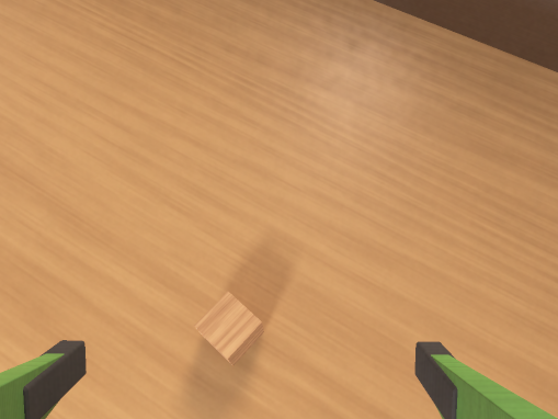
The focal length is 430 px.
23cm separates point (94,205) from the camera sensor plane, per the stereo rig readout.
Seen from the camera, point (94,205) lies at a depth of 23cm.
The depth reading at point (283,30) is 29cm.
